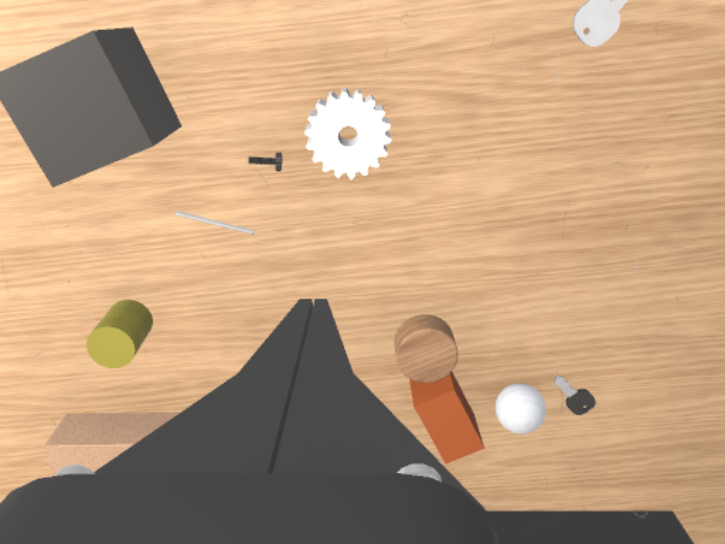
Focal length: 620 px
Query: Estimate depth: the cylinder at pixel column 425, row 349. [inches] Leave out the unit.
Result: 17.2
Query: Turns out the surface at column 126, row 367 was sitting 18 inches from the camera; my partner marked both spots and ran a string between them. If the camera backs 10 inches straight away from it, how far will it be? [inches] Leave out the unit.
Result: 28
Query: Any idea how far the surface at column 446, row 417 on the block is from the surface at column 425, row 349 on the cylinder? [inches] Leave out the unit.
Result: 2
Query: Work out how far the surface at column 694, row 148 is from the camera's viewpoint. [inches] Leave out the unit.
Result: 15.8
